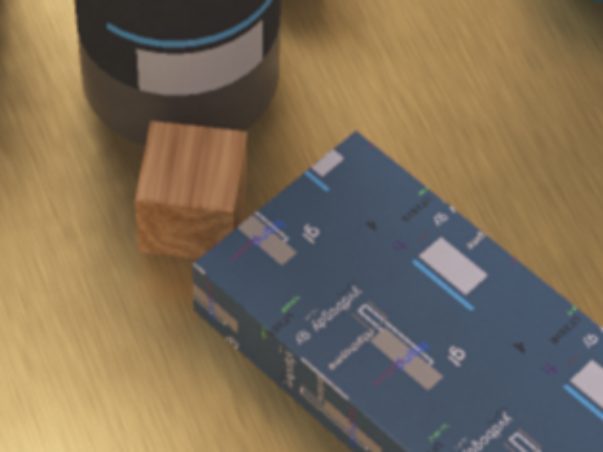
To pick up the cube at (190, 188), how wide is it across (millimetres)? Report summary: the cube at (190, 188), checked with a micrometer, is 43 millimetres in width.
43 millimetres

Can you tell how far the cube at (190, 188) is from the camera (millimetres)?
943 millimetres

